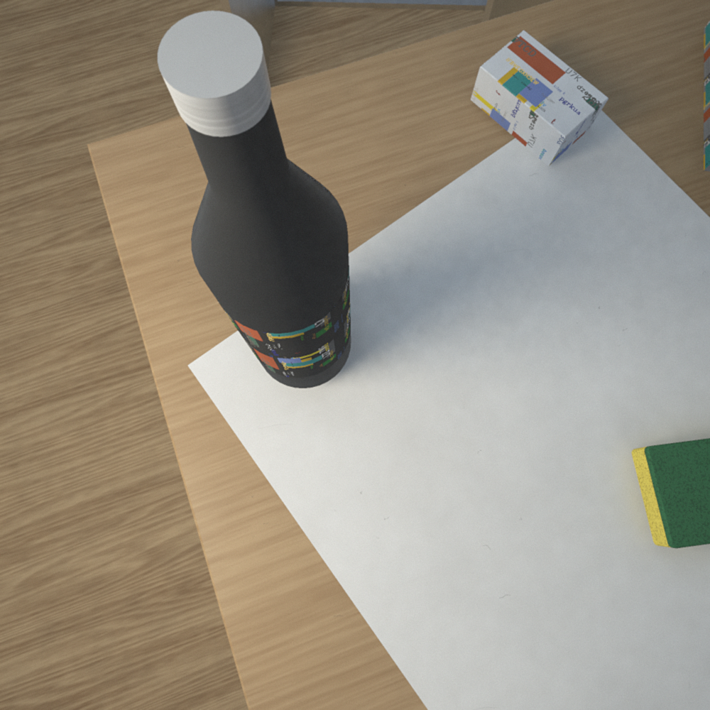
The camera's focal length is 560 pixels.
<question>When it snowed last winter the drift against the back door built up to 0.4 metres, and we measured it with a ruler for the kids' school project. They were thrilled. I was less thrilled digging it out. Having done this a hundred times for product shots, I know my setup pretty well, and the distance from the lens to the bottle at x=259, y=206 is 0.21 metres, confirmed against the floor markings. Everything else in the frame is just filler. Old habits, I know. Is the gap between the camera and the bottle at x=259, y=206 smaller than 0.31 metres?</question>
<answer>yes</answer>
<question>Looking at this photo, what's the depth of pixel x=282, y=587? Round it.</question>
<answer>about 0.4 metres</answer>
